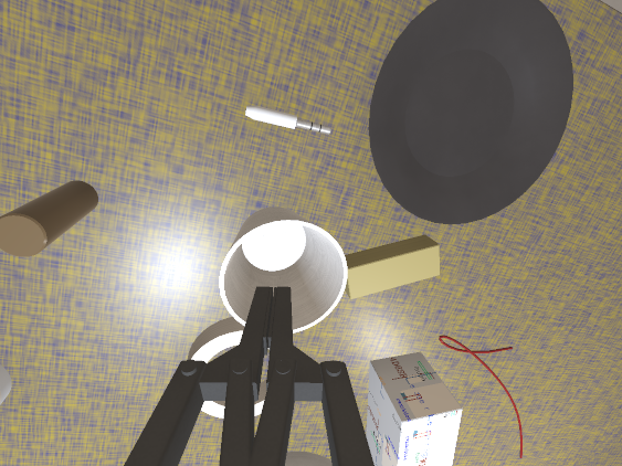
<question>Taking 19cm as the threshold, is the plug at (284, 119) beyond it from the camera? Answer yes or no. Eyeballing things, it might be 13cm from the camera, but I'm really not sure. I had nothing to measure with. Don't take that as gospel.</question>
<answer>Yes</answer>
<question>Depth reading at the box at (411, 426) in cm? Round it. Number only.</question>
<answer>32</answer>
